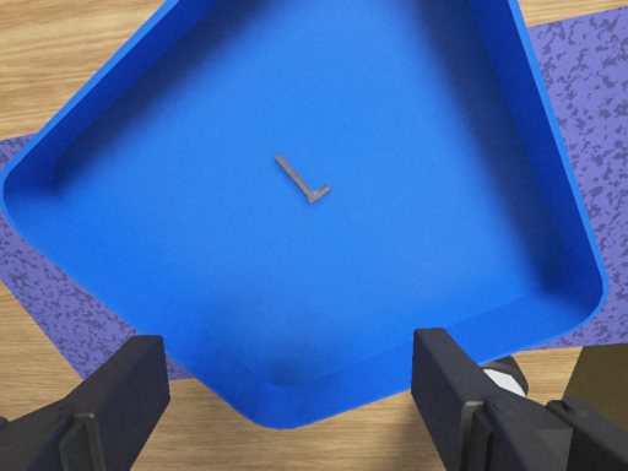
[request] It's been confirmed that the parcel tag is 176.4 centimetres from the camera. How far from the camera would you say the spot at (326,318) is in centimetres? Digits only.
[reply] 27.8
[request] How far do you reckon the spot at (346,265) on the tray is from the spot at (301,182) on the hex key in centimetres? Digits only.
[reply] 7.6
